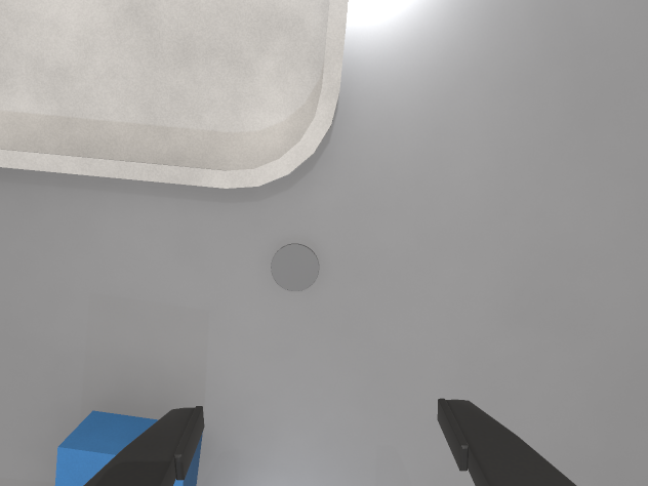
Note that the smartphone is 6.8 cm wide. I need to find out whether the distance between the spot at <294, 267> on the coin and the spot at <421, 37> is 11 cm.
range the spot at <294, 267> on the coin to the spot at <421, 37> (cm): 11.4
